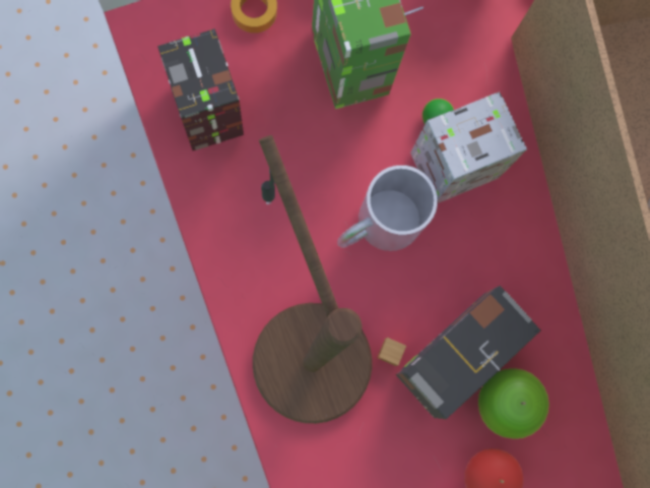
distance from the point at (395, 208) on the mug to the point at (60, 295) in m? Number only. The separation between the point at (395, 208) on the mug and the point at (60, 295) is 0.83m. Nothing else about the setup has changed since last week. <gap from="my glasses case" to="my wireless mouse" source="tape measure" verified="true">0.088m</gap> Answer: 0.83
